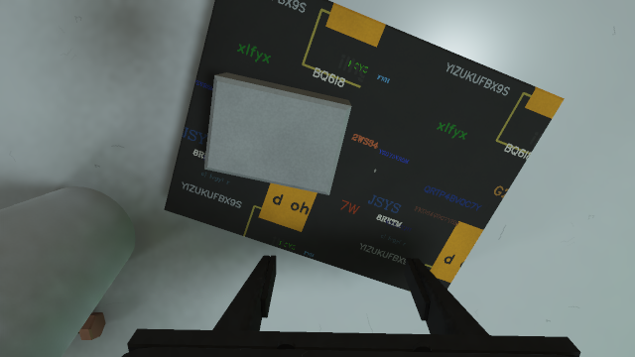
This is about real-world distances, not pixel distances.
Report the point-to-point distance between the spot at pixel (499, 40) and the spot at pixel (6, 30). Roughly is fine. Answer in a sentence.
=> A string stretched from the spot at pixel (499, 40) to the spot at pixel (6, 30) would measure 20 cm.
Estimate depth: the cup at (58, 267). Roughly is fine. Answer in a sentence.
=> The camera is separated from the cup at (58, 267) by 12 cm.
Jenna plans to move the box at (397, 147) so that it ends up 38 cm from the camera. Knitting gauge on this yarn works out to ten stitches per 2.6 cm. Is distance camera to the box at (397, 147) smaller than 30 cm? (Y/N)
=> Y
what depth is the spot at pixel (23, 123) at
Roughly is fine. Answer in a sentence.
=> In camera coordinates, the spot at pixel (23, 123) has a depth of 16 cm.
